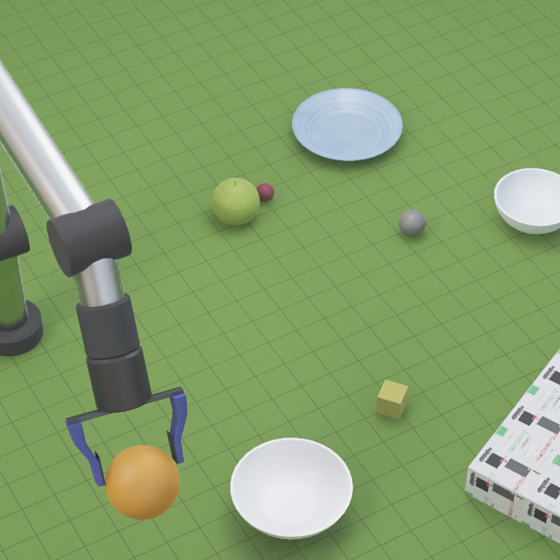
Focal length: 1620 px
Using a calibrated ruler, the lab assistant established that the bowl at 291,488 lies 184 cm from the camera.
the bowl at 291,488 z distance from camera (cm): 184
